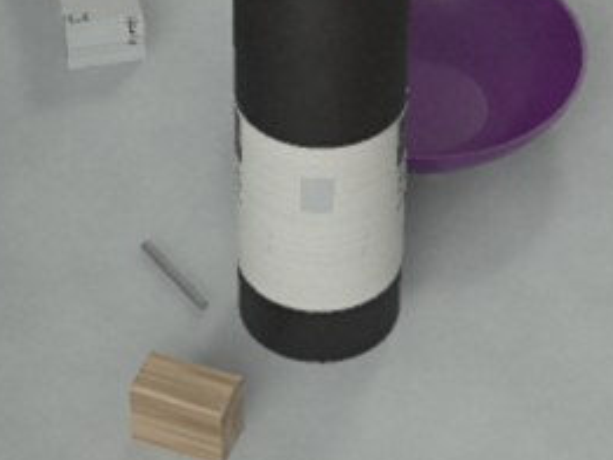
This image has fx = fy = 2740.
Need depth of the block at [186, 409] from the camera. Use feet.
4.5
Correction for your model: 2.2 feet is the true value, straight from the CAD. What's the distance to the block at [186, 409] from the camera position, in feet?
2.2
